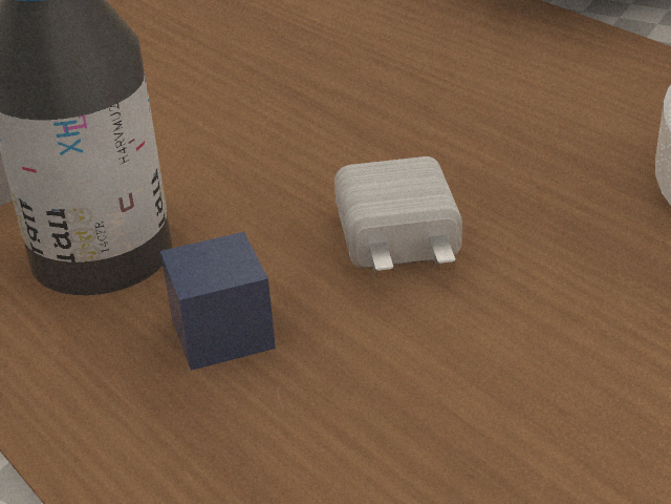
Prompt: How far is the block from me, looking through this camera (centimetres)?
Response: 35 cm

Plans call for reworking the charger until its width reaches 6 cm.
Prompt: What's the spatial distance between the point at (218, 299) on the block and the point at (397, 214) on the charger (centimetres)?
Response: 8 cm

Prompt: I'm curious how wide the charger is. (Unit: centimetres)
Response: 4 cm

